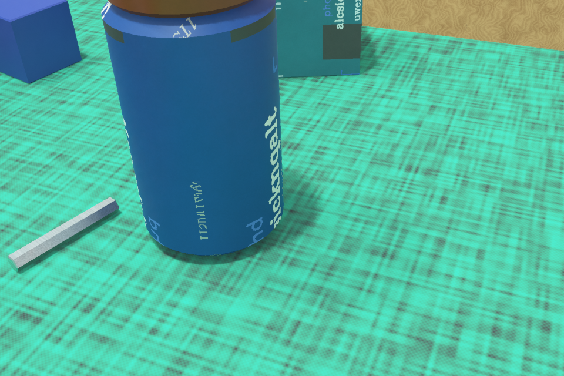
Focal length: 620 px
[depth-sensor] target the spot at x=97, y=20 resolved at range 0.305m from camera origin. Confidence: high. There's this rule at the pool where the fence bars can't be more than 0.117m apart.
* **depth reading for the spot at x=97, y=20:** 0.305m
